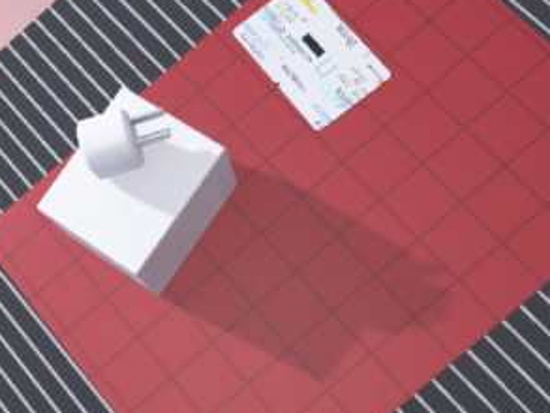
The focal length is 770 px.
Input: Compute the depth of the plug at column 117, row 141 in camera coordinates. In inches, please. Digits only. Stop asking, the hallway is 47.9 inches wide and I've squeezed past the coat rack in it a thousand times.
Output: 15
